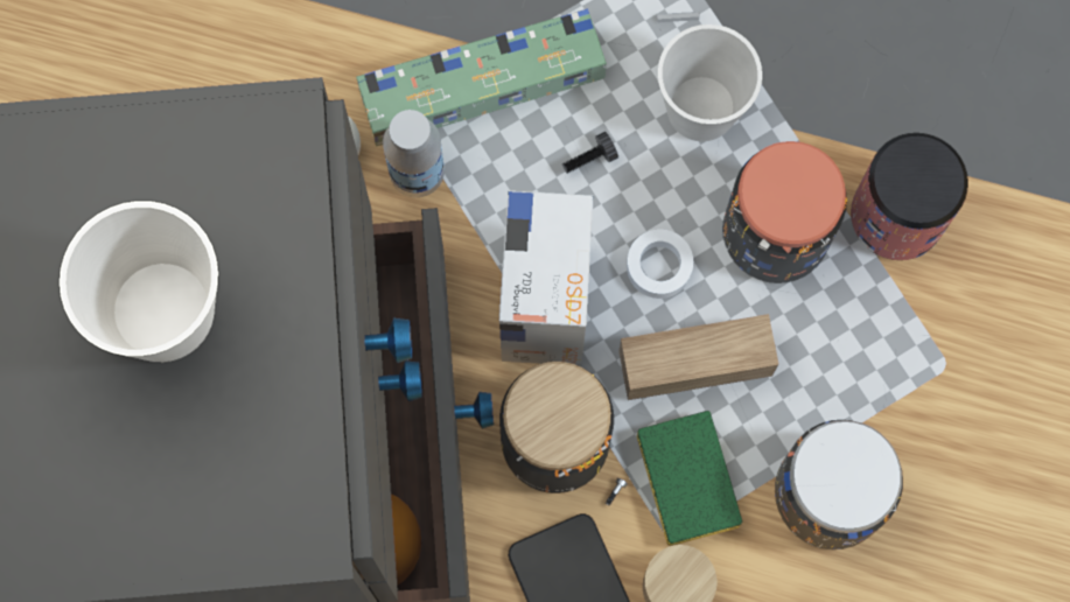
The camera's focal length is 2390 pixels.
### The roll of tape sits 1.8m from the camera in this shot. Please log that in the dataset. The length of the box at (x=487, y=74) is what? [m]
0.19 meters

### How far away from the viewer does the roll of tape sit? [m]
1.8 meters

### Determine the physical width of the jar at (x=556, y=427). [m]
0.08 meters

